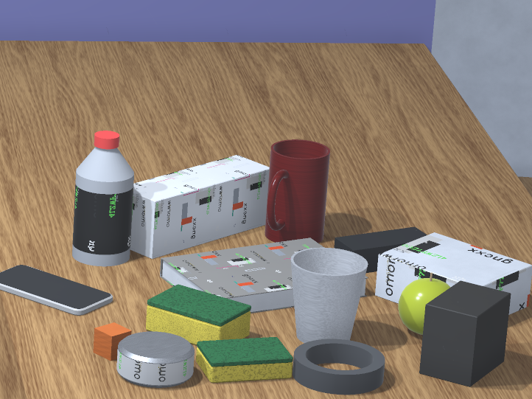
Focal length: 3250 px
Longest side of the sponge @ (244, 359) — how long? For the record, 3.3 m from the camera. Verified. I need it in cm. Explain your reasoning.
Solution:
Distance from the camera ≈ 330.0 cm (given)
Endpoints: (197, 362), (292, 357)
Apparent size = √((292 − 197)² + (362 − 357)²) = 95 px
Physical size = distance from the camera × apparent size / focal length = 330.0 × 95 / 3250 = 9.6 cm
